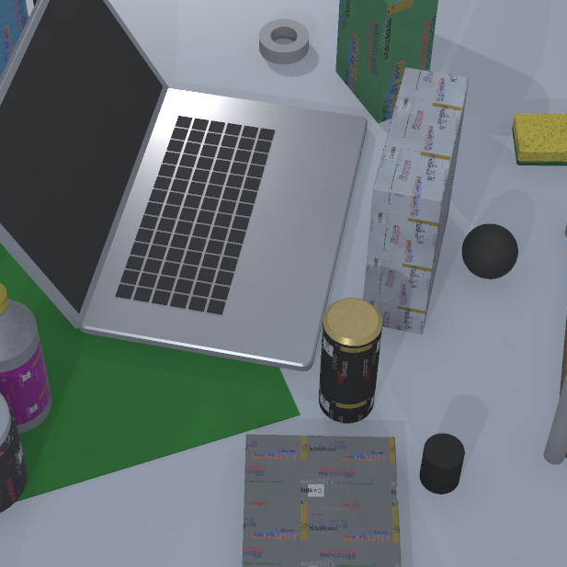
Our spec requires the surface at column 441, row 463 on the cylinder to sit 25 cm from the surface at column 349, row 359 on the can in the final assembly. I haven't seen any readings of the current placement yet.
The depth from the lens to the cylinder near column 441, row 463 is 128 cm.
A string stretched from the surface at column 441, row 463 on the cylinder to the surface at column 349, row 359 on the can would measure 12 cm.
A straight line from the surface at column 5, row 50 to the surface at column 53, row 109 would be 16 cm long.
